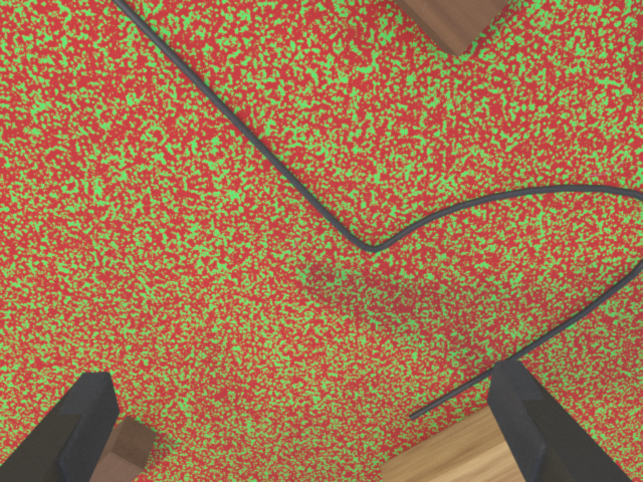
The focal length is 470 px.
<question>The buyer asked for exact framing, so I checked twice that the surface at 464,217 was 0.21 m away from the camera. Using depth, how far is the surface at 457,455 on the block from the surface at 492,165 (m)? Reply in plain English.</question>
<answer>Straight line: 0.151 m.</answer>
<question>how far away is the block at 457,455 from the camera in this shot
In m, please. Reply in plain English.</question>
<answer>0.246 m.</answer>
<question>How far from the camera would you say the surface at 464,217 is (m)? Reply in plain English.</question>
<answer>According to the information above, 0.21 m.</answer>
